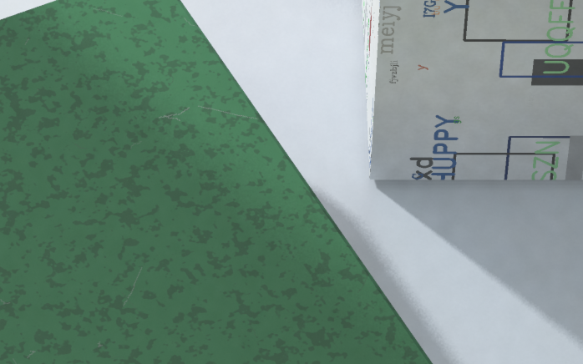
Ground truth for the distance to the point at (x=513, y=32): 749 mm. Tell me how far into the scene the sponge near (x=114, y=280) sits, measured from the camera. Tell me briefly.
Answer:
725 mm.
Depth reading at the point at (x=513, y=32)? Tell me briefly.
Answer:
The camera is 749 mm from the point at (x=513, y=32).
